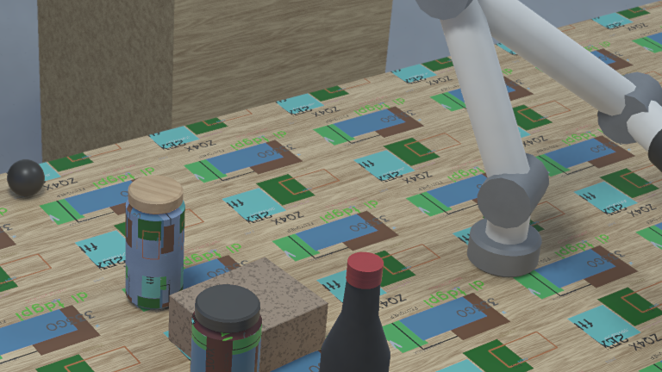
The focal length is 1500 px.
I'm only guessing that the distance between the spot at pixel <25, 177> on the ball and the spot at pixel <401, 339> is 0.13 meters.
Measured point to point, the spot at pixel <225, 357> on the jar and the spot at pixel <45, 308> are 0.28 meters apart.
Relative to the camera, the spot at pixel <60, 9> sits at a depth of 3.02 meters.
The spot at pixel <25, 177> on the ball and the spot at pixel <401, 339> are 0.48 meters apart.
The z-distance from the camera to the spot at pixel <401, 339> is 1.54 meters.
